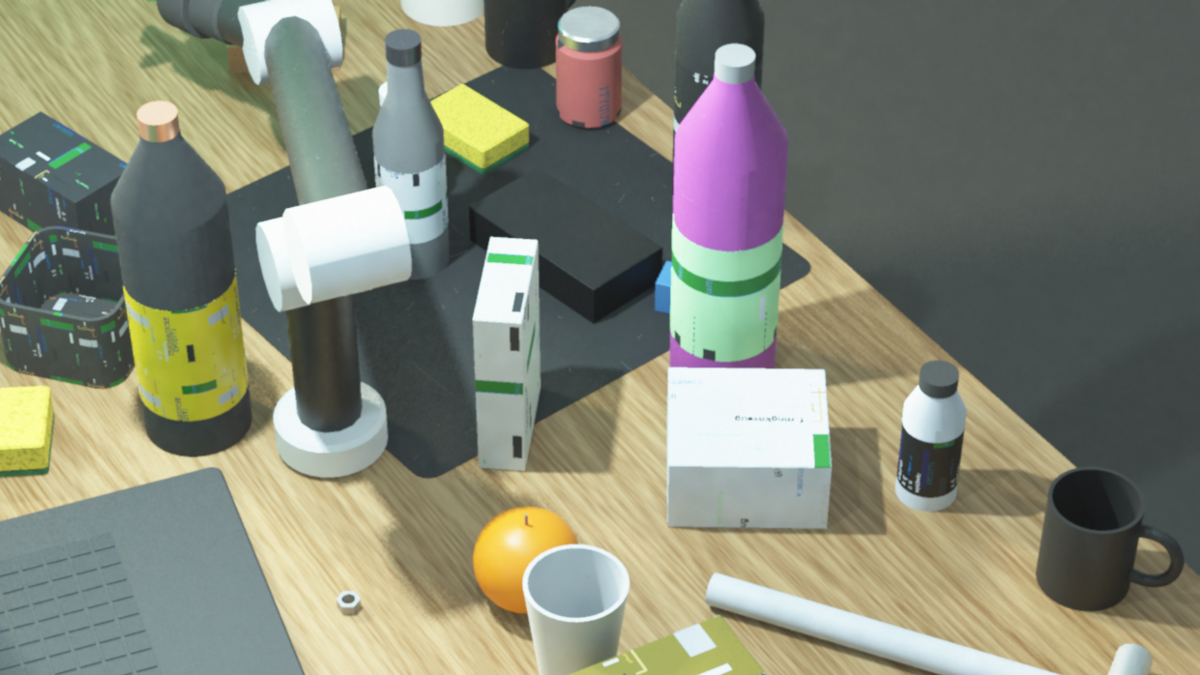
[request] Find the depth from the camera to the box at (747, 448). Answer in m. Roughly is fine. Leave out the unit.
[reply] 2.1
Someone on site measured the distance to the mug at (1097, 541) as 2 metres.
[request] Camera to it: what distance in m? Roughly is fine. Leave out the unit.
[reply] 2
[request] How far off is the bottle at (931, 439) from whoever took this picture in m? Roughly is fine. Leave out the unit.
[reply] 2.1
